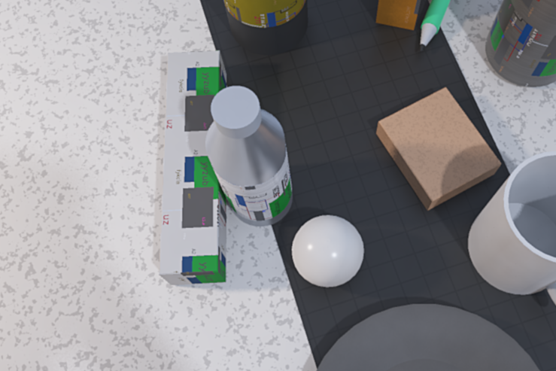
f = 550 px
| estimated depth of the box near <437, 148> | 469 millimetres |
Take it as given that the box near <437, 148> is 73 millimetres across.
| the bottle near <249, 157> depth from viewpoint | 360 millimetres |
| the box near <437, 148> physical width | 73 millimetres |
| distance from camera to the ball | 404 millimetres |
